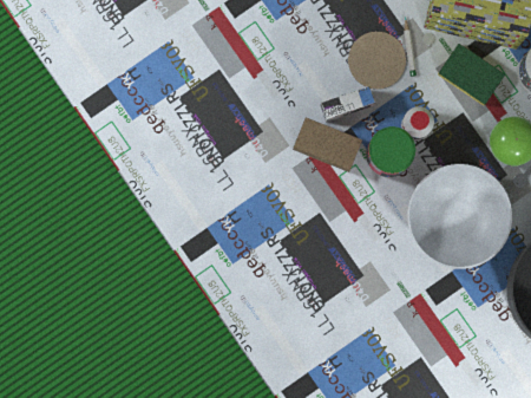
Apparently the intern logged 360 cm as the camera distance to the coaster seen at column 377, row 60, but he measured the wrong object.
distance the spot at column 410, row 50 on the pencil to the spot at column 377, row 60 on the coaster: 6 cm
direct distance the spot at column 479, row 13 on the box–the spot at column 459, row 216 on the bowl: 37 cm
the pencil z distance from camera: 490 cm
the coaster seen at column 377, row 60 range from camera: 491 cm
